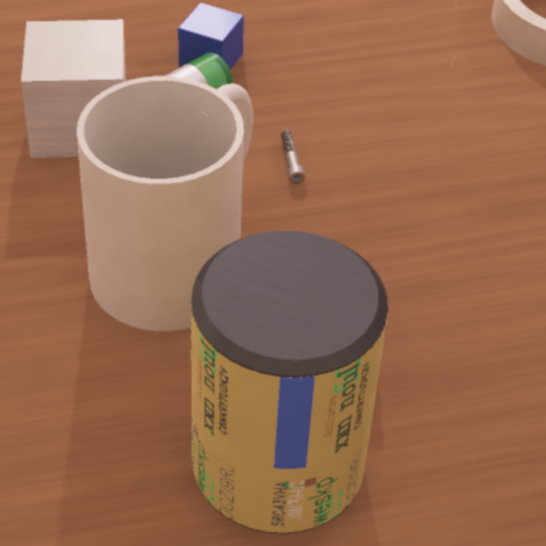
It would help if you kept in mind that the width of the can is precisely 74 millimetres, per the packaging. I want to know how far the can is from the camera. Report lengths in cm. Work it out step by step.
Actual span = 7.4 cm (your figure)
Edges: (192, 382), (376, 382)
Span in the image = 376 - 192 = 184 px
Focal length ≈ 1320 px
Distance from the camera = focal length · actual span / span in the image = 1320 · 7.4 / 184 = 53.1 cm
